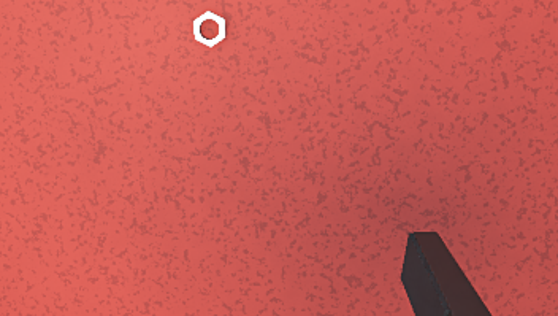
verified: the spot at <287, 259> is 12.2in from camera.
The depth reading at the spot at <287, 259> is 12.2in.
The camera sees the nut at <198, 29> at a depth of 10.5in.
